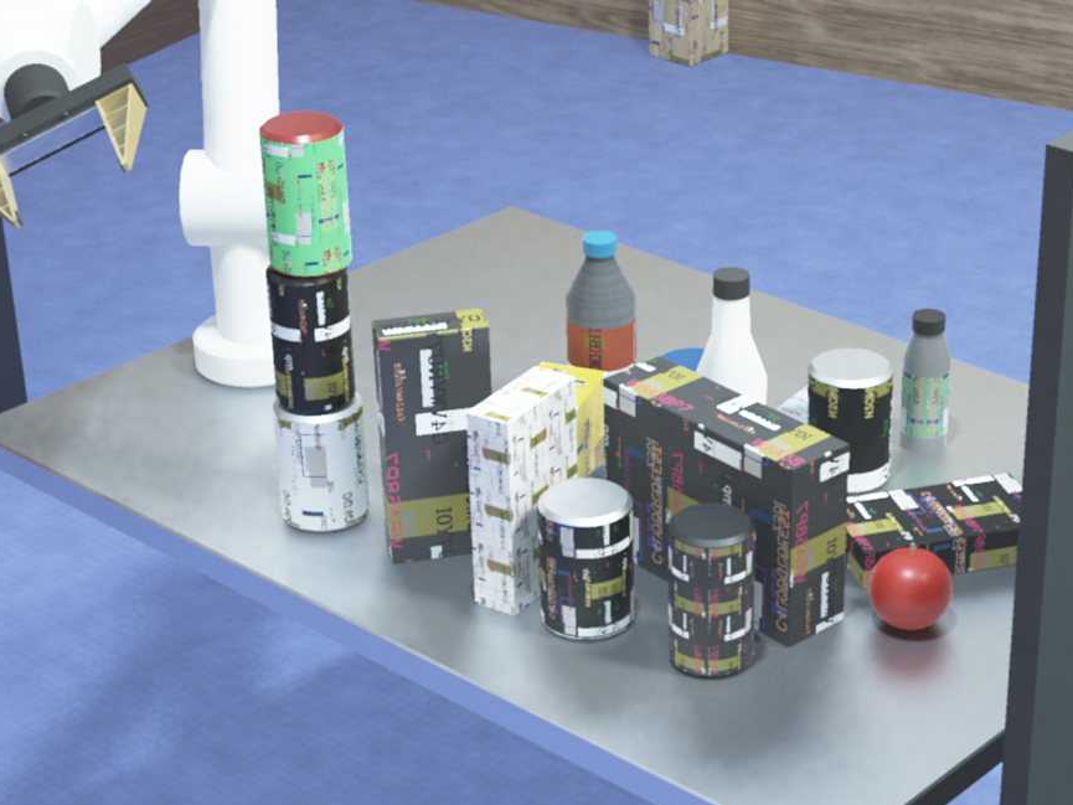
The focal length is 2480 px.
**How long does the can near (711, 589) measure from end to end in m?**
0.13 meters

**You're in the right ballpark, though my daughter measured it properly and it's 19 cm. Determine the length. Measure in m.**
0.19 meters

